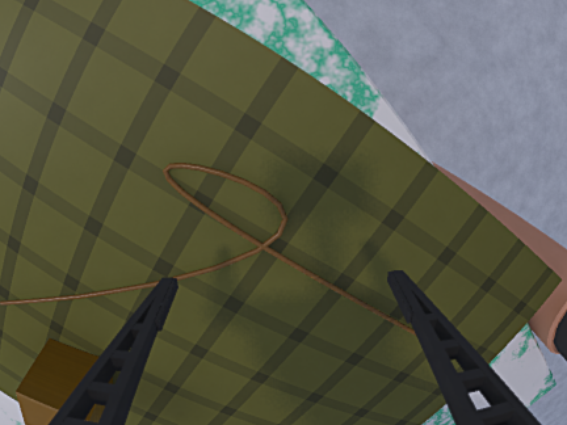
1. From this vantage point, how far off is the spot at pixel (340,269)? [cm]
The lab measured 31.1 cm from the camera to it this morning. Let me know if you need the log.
31.1 cm
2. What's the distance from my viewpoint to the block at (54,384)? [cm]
28 cm
